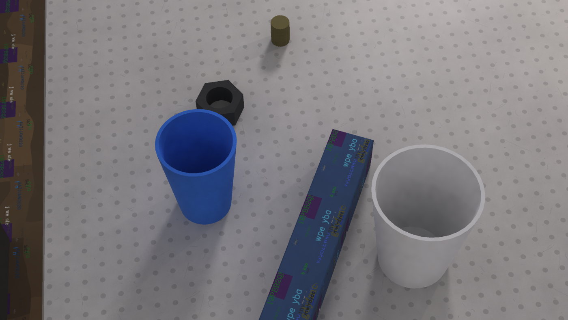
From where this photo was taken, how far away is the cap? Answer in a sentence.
The camera is separated from the cap by 0.872 m.
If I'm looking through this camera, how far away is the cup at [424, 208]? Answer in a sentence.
The z-distance from the camera to the cup at [424, 208] is 0.752 m.
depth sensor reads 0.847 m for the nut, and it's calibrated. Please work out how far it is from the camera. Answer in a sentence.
The nut has a depth from the camera of 0.847 m.
